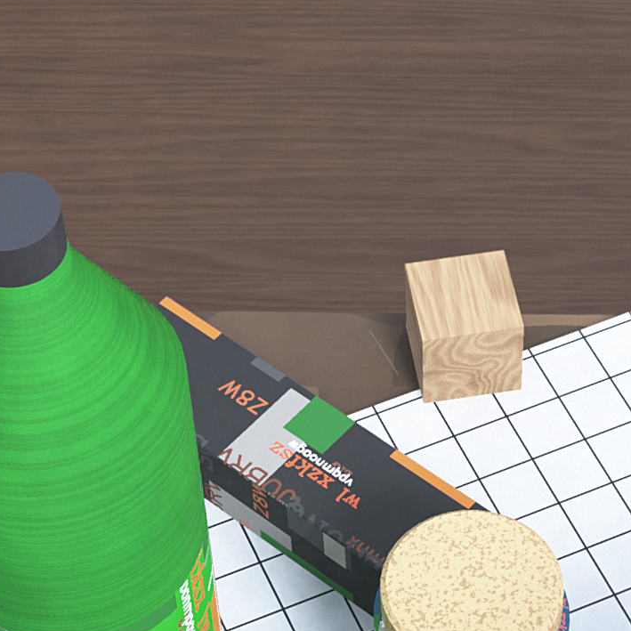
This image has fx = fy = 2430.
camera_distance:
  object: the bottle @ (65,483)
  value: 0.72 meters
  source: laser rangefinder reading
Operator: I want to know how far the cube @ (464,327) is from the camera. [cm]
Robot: 100.2
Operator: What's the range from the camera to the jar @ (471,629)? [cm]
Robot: 83.6
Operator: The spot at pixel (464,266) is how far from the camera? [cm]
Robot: 102.3
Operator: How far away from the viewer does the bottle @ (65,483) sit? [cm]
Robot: 72
